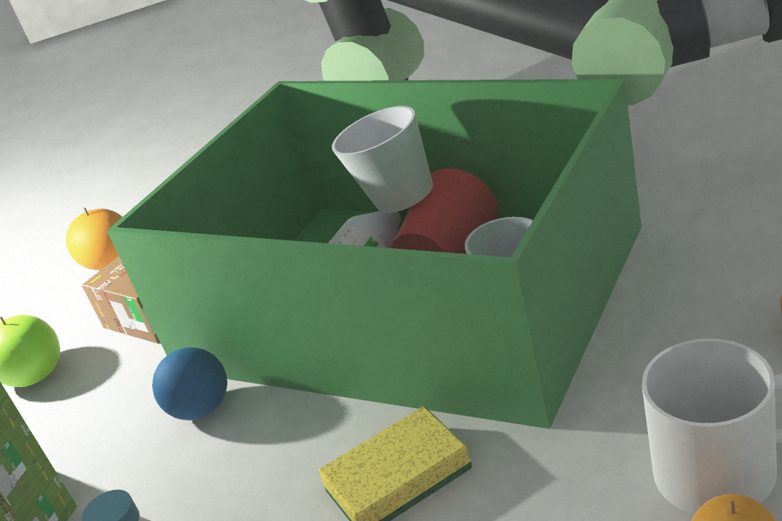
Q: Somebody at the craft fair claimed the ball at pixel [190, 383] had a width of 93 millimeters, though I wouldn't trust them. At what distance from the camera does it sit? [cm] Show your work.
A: Real span ~ 6.4 cm
Edges: (163, 410), (215, 357)
Span in the image = sqrt((215 - 163)**2 + (410 - 357)**2) = 74 px
Focal length ~ 980 px
Distance = focal length * real span / span in the image = 980 * 6.4 / 74 = 84.8 cm
